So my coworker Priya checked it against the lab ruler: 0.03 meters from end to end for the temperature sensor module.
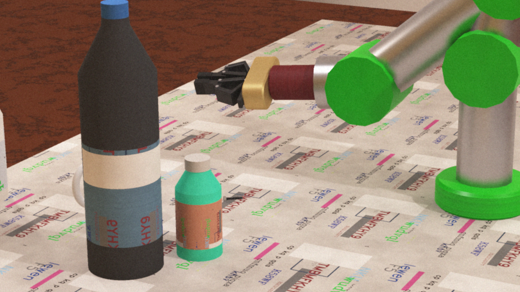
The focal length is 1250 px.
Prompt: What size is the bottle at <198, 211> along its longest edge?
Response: around 0.13 meters

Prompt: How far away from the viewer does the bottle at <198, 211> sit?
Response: Maybe 1.43 meters.

